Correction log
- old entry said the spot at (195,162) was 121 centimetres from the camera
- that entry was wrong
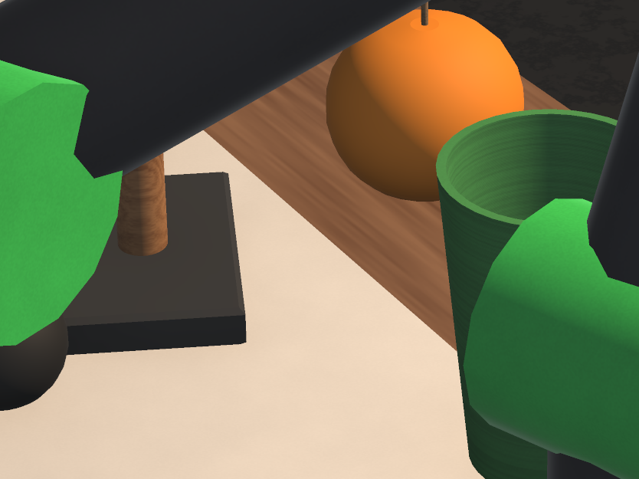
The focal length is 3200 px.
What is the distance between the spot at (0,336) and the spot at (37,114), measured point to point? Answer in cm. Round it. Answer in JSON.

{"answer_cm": 5}

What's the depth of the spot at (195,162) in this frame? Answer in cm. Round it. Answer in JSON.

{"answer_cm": 119}

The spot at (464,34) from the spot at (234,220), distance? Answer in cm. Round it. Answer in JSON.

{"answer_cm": 11}

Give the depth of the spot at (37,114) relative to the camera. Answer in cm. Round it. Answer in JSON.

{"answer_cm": 73}

